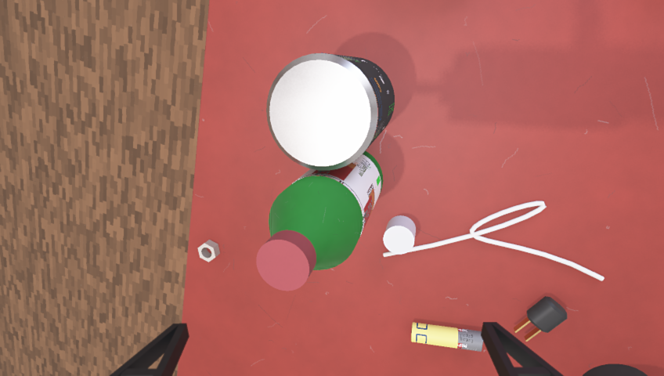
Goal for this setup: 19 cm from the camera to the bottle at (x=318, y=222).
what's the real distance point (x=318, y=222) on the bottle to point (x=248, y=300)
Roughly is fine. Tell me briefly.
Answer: 25 cm
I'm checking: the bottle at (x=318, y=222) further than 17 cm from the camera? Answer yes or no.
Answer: Yes
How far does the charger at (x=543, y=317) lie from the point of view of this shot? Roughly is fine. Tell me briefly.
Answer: 34 cm, roughly.
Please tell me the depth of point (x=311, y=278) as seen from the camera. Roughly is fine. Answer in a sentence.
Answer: Its depth is about 41 cm.
